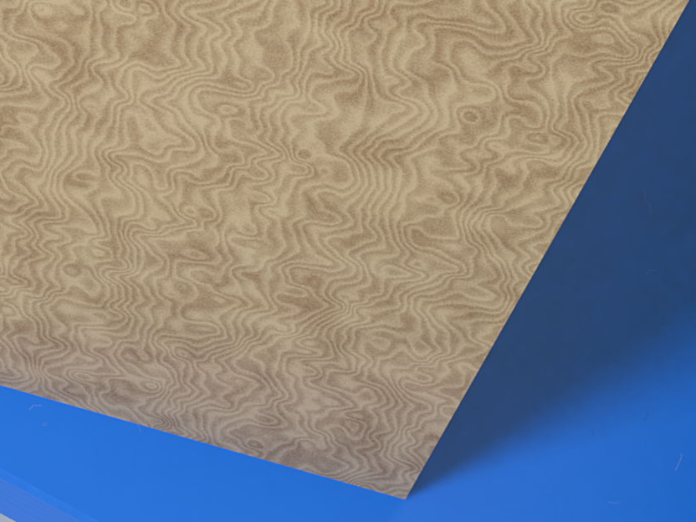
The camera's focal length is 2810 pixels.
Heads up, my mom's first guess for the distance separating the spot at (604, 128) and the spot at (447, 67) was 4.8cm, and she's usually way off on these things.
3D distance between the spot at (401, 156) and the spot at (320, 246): 5.7cm
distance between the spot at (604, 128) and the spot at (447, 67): 4.4cm
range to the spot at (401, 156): 74.5cm
